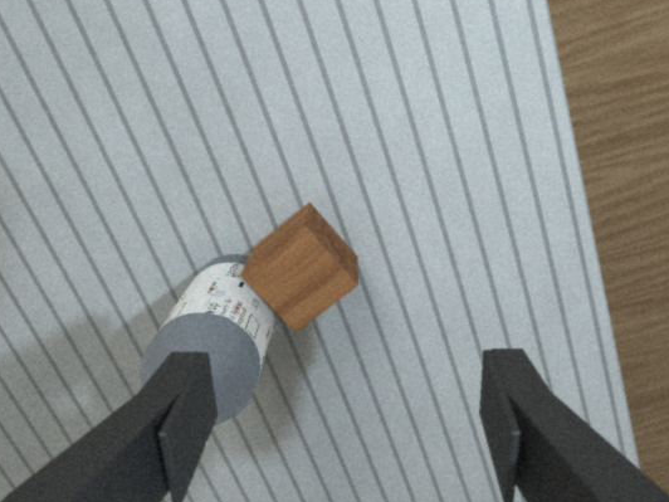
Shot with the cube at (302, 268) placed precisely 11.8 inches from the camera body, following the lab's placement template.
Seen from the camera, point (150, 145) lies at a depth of 12.8 inches.
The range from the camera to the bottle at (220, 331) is 10.2 inches.
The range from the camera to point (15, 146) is 12.9 inches.
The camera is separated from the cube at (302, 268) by 11.8 inches.
